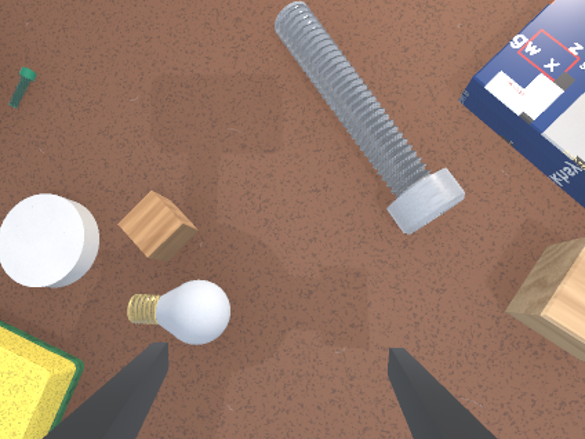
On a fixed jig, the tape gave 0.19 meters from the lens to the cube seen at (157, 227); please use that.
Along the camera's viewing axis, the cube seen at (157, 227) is 0.19 meters out.
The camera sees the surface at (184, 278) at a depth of 0.207 meters.
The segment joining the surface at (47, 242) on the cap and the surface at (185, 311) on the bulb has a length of 0.087 meters.
